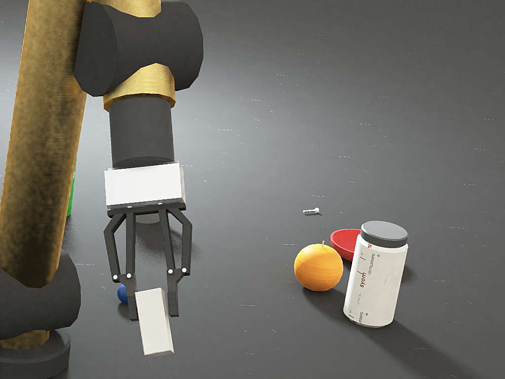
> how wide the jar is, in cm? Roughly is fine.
8
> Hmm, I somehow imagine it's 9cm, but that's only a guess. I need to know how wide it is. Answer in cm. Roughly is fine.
8
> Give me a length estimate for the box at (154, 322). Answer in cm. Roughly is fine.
7
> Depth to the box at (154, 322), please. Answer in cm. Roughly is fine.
132
